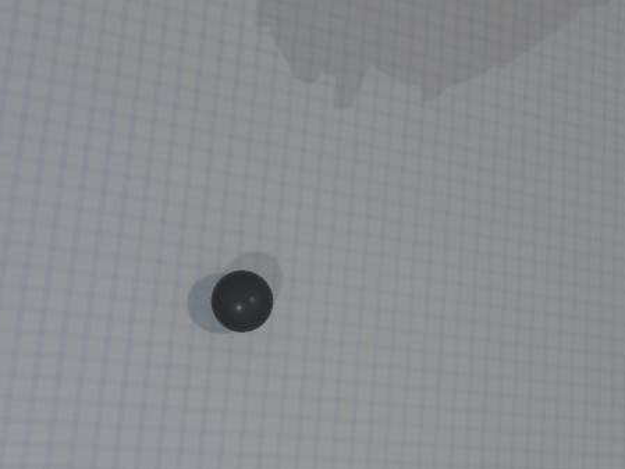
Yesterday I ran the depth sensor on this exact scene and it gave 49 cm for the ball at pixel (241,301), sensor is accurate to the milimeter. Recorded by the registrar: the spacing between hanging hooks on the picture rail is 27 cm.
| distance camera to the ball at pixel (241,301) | 49 cm. |
